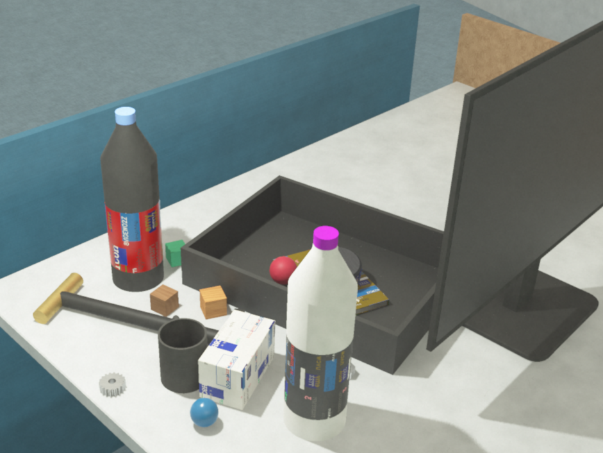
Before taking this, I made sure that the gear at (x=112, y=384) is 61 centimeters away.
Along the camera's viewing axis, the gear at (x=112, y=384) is 61 centimeters out.
